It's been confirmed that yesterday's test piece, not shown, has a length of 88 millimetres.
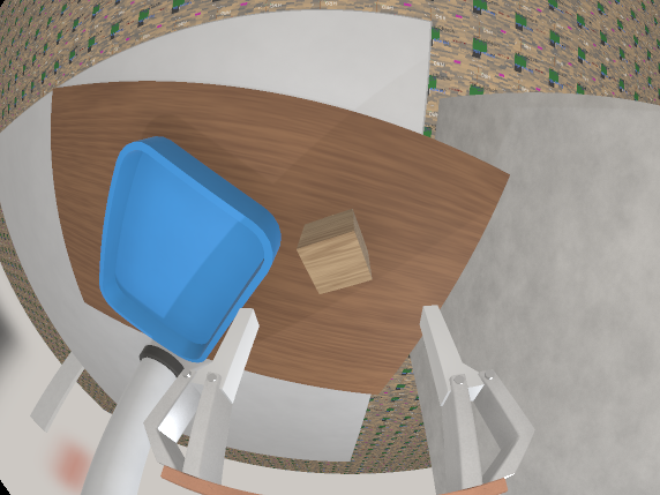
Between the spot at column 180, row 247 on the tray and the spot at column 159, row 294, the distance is 94 millimetres.
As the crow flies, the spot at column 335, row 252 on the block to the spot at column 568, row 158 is 363 millimetres.
